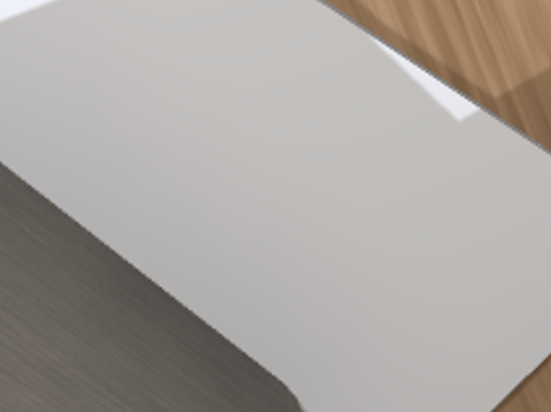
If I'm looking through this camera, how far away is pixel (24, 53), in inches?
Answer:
6.6 inches
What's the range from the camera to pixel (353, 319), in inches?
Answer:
7.6 inches
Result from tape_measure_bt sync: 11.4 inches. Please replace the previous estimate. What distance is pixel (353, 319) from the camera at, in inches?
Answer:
11.4 inches
